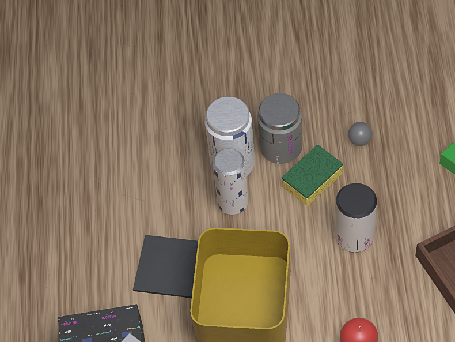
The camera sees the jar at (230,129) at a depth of 2.1 m.
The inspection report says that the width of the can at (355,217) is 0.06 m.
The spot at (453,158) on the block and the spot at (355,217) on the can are 0.24 m apart.
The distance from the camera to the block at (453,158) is 2.04 m.
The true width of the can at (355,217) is 0.06 m.
